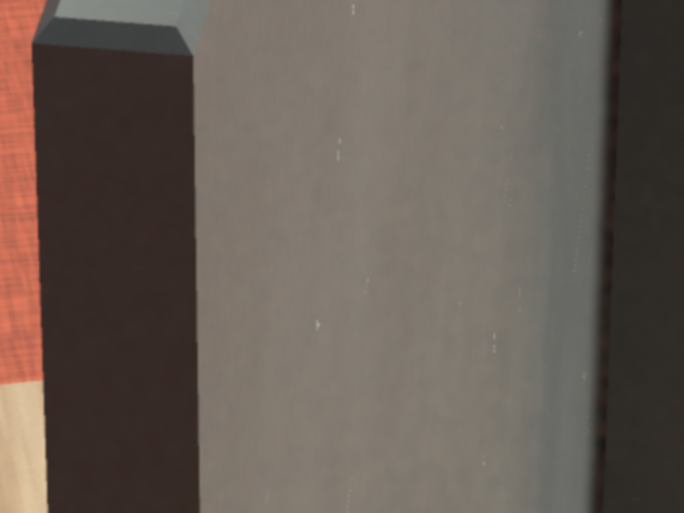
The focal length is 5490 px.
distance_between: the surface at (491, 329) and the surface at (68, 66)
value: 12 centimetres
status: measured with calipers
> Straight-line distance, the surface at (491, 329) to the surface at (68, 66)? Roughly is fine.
12 centimetres.
